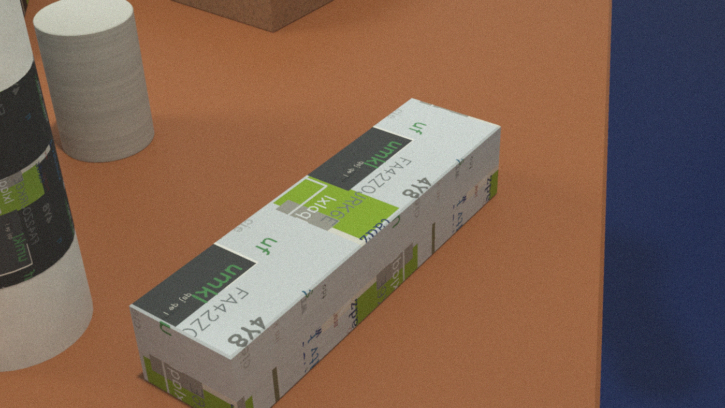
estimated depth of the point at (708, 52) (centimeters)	229.1
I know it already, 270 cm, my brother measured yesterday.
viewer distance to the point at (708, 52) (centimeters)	270
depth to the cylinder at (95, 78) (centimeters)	56.4
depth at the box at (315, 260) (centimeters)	43.8
